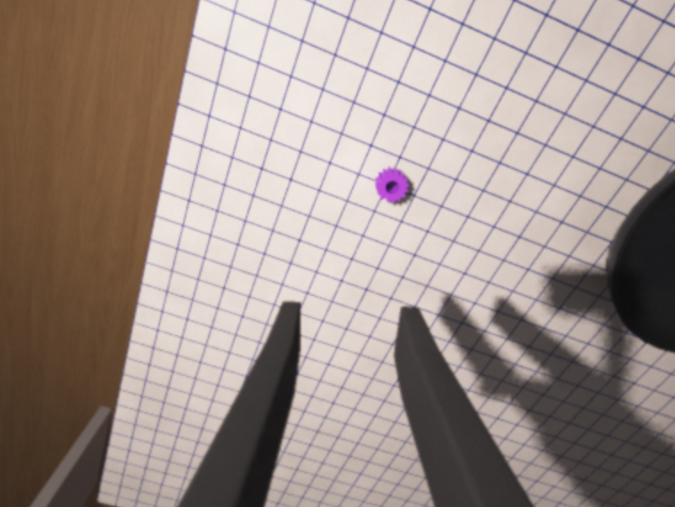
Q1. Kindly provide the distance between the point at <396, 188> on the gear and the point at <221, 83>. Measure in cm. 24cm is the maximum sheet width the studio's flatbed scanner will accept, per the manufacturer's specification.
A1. 14.2cm

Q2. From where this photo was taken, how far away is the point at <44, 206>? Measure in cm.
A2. 122.1cm

